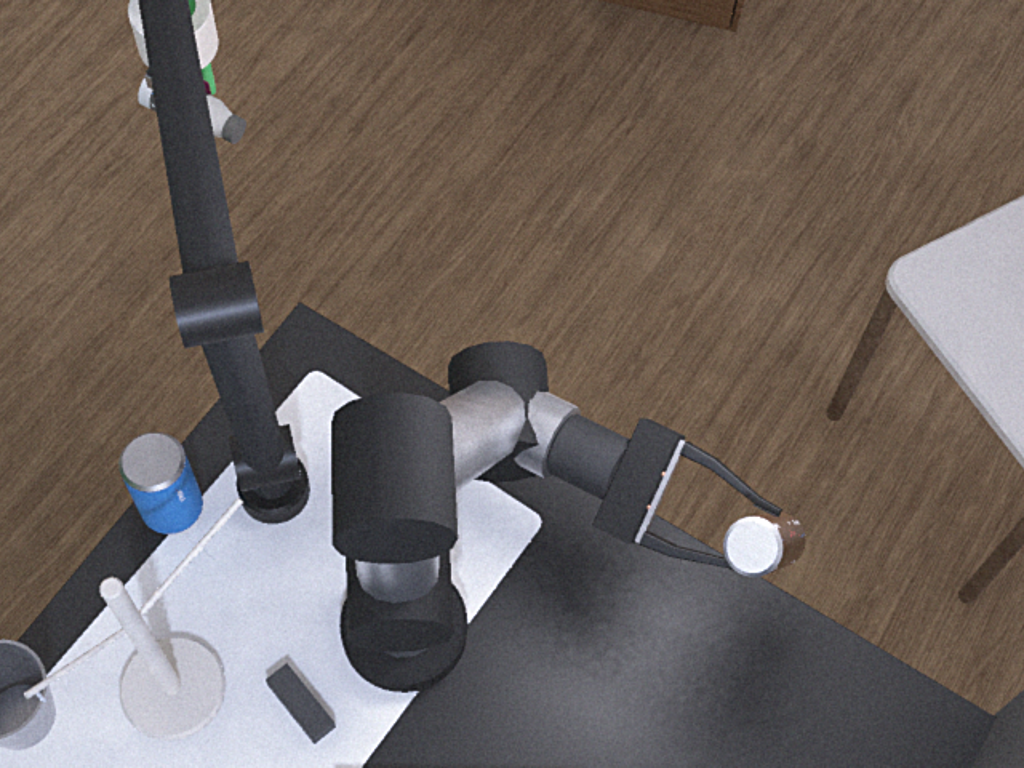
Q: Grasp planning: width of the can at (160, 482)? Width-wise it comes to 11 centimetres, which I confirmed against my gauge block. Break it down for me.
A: Real span ≈ 11.0 cm, as given
No estimate is needed, so the answer is 11.0 cm.
